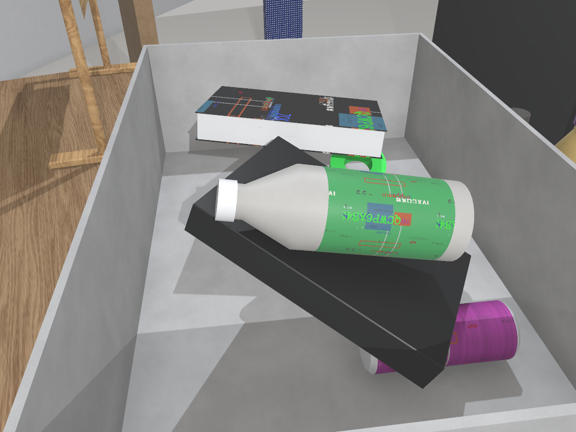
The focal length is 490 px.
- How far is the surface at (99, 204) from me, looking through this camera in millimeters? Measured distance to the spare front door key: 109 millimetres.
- 392 millimetres
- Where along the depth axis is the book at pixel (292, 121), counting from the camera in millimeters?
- 512 millimetres
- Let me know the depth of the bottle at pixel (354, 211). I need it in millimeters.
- 339 millimetres
